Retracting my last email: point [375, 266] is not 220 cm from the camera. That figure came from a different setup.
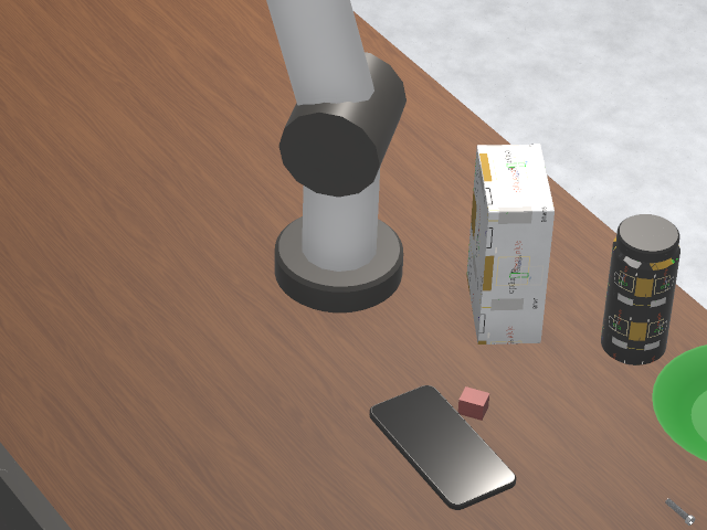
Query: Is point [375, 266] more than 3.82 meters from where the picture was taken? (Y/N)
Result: N
